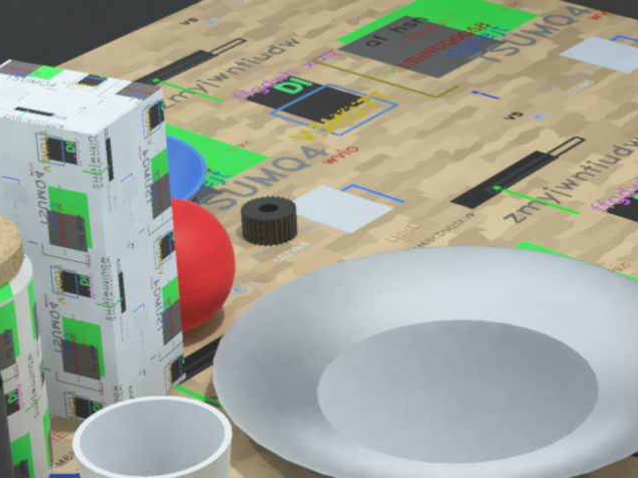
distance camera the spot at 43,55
Around 3.85 m

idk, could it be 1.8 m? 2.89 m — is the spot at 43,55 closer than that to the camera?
No

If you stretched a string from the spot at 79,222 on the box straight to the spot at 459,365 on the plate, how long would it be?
Around 0.23 m

